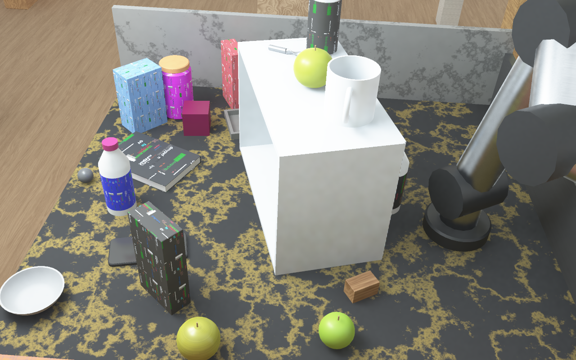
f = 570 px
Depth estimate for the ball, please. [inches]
49.4 inches
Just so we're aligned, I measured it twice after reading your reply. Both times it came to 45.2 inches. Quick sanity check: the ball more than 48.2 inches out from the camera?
no
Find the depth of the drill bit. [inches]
42.7 inches
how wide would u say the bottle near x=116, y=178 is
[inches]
2.1 inches
